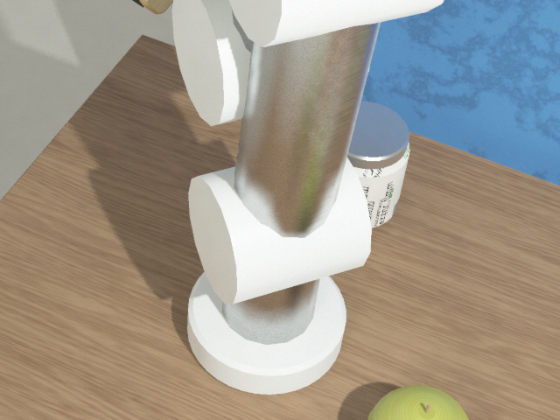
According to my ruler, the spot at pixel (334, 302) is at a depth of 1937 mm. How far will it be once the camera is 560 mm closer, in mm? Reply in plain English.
Going by the figure you gave, it's 1377 mm.

